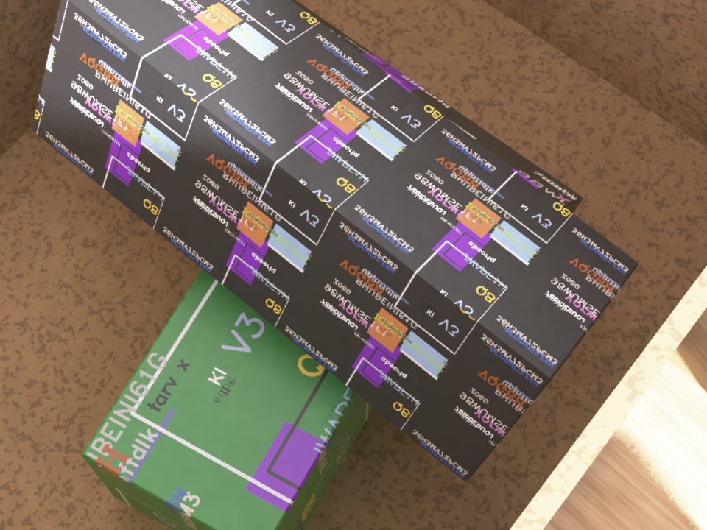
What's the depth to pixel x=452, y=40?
0.607 m.
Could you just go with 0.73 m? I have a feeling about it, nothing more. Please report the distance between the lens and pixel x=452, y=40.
0.607 m.
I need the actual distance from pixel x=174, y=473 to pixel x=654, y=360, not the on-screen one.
0.2 m.
